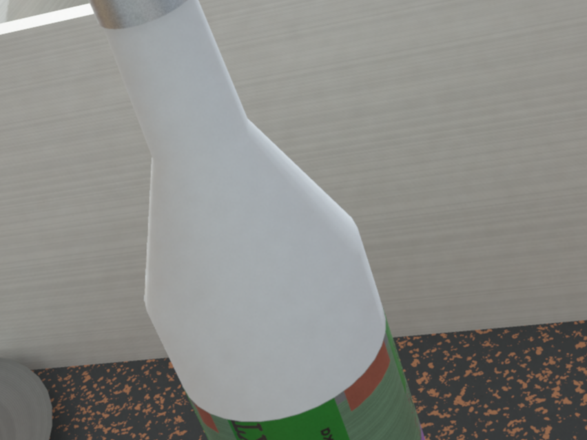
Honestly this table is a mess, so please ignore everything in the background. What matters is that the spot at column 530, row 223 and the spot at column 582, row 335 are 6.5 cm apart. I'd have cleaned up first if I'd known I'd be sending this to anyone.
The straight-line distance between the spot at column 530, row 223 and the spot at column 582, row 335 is 6.5 cm.
